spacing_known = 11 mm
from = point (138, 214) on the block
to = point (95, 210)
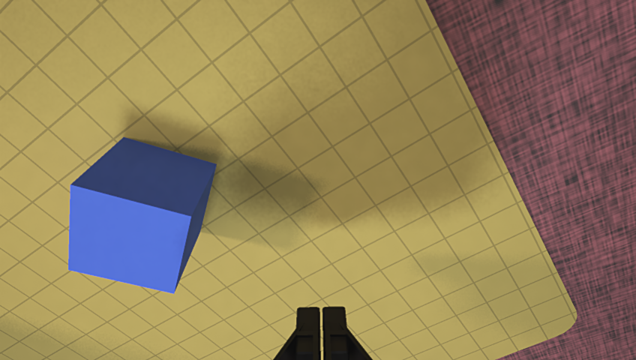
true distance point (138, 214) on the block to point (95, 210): 11 mm
